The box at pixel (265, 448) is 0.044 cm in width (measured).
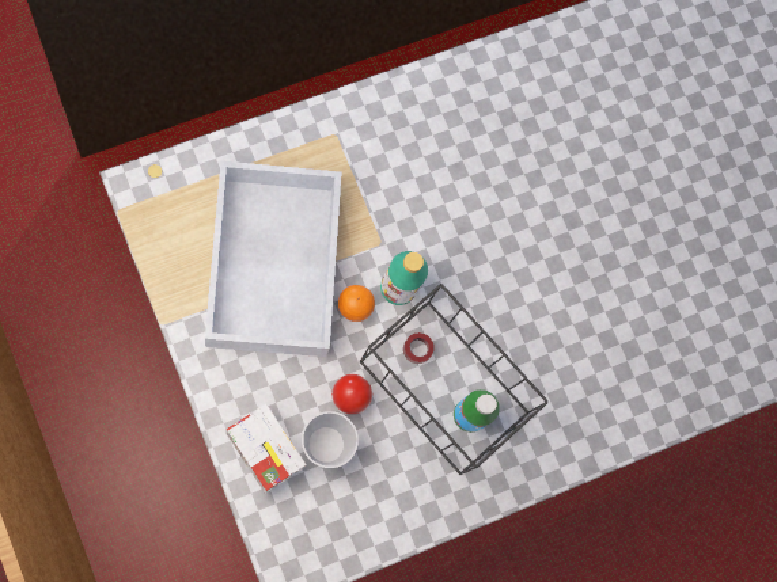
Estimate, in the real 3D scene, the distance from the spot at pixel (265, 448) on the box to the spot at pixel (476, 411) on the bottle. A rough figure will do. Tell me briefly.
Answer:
Close to 34 cm.
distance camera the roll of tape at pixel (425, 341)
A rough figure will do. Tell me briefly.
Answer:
204 cm.
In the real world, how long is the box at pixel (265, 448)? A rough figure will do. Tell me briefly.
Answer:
Looks like 12 cm.
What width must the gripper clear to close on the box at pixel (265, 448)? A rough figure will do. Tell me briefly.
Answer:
It looks closer to 8 cm, so I'd double-check that 0.044 cm.
